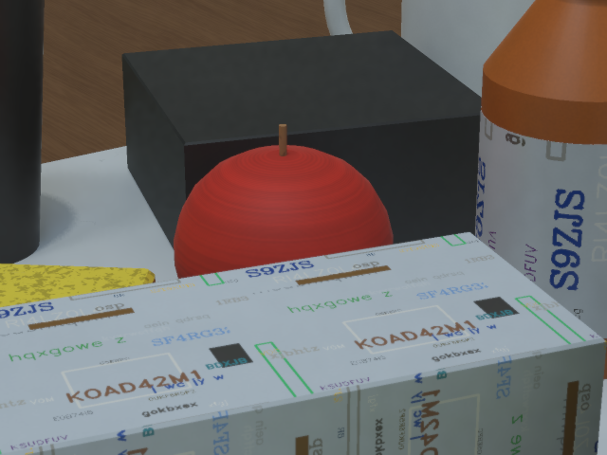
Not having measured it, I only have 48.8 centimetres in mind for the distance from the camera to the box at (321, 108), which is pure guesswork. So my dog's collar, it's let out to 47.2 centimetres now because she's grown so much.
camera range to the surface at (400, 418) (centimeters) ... 33.8
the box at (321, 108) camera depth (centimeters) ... 57.7
